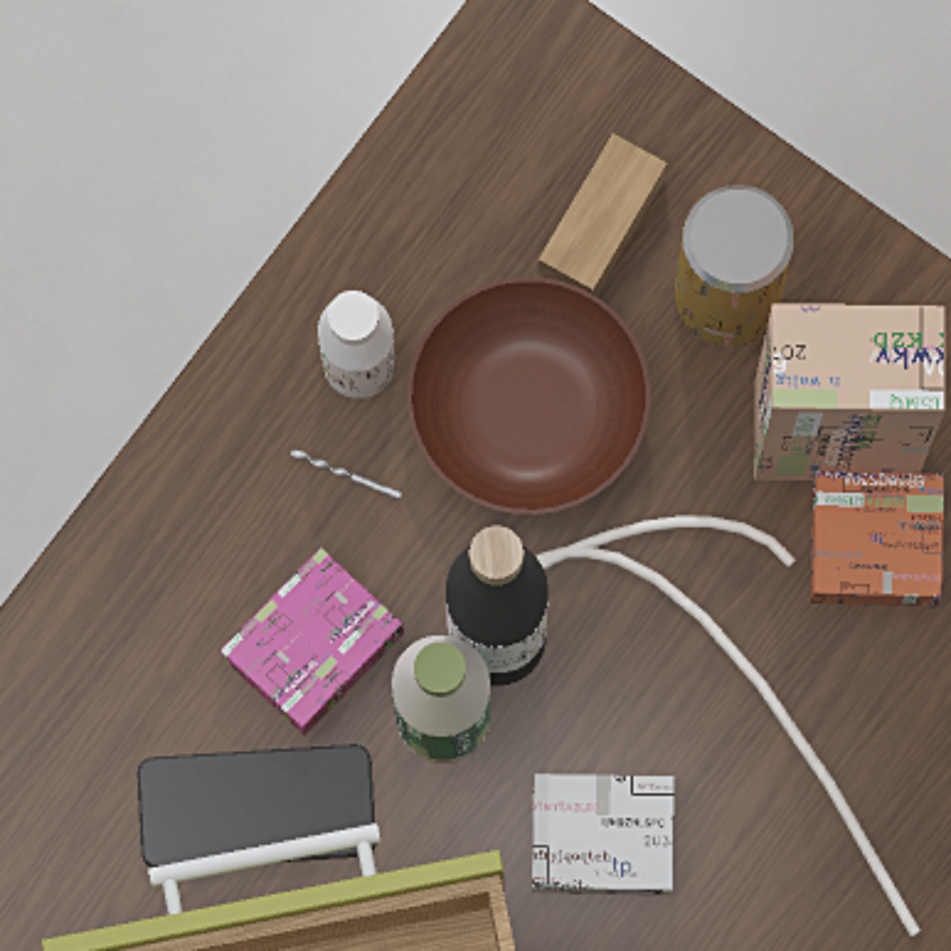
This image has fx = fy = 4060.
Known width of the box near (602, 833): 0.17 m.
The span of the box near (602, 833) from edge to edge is 0.17 m.
